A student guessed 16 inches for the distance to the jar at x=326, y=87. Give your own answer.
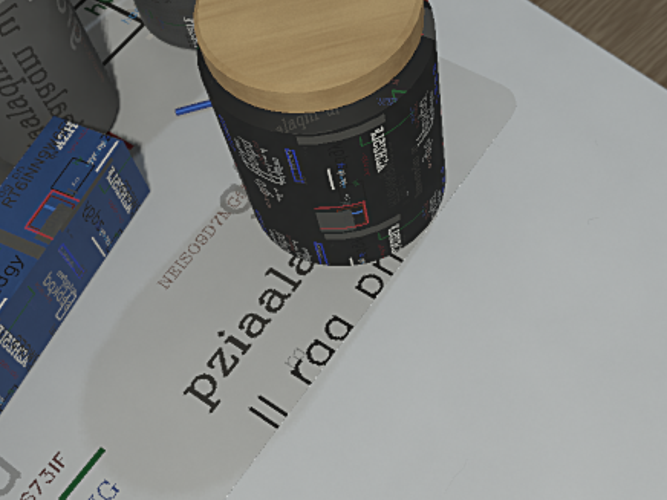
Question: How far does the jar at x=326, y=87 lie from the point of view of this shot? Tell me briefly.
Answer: Maybe 12.7 inches.

